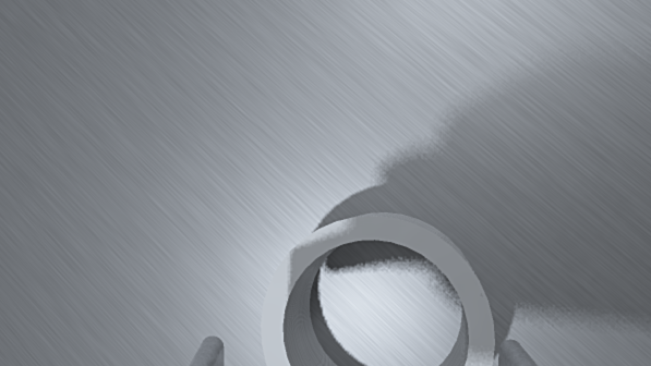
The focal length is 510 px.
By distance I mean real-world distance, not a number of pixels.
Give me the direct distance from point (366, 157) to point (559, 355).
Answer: About 13 centimeters
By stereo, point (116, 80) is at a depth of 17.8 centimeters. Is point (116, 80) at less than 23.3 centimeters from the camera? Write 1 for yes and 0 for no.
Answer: 1
